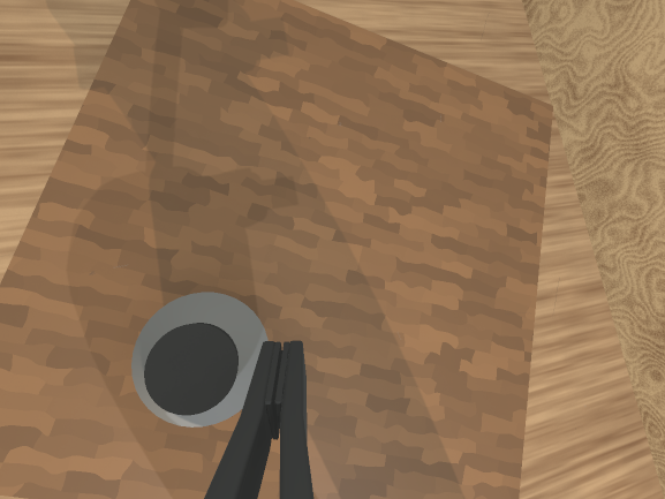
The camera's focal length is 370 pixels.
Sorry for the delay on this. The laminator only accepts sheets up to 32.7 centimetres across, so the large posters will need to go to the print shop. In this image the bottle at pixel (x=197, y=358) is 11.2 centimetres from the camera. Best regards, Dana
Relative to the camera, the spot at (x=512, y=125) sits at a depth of 28.2 centimetres.
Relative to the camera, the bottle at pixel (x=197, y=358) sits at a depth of 11.2 centimetres.
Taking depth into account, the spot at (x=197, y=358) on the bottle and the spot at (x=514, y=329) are 21.6 centimetres apart.
